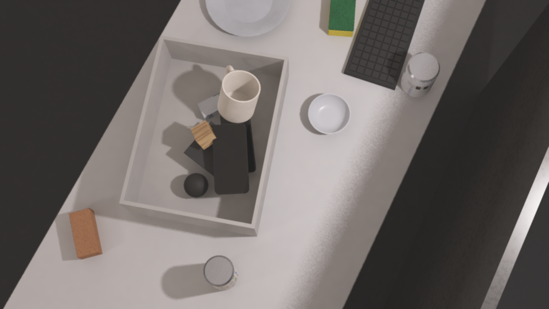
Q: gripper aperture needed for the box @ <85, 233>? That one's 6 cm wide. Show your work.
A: Physical size = 6.0 cm, as given
Answer: 6.0 cm
